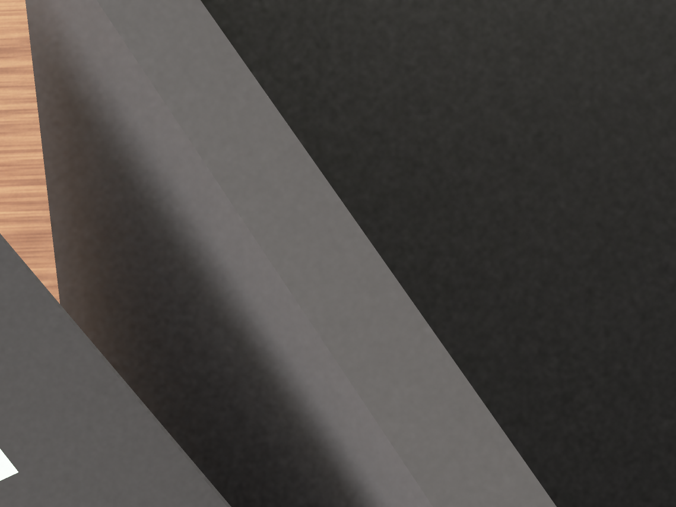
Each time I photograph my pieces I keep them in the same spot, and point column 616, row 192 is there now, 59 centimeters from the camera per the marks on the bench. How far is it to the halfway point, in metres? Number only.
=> 0.295
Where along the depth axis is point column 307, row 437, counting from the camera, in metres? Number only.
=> 0.446
